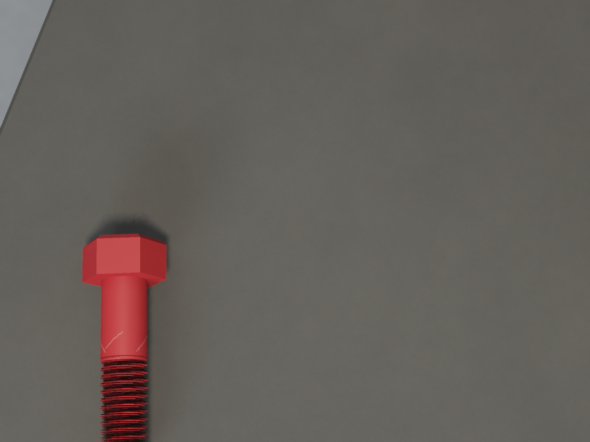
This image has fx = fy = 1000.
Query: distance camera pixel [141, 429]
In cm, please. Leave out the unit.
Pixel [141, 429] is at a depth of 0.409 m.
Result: 40.9
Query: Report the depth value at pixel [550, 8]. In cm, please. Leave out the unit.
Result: 47.3
